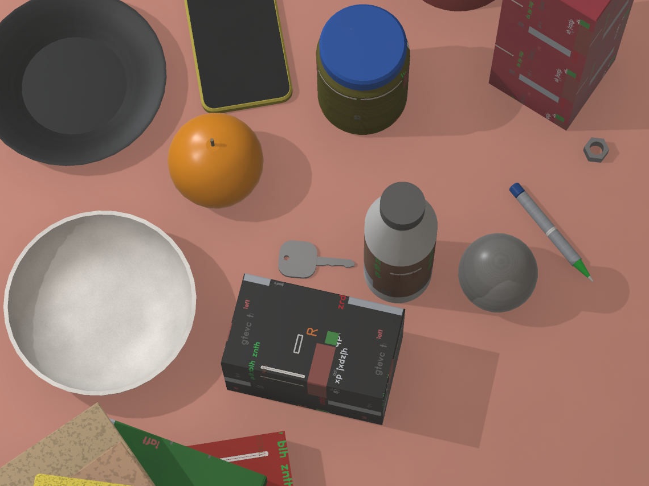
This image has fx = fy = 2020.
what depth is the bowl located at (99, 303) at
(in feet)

About 4.8 feet from the camera.

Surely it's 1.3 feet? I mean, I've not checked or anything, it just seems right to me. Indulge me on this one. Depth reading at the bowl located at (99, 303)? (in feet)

Somewhere near 4.8 feet.

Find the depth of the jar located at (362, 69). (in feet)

Looks like 4.6 feet.

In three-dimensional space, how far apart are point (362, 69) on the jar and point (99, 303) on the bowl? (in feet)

roughly 0.8 feet

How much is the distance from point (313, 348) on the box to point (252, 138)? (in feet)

I get 0.6 feet.

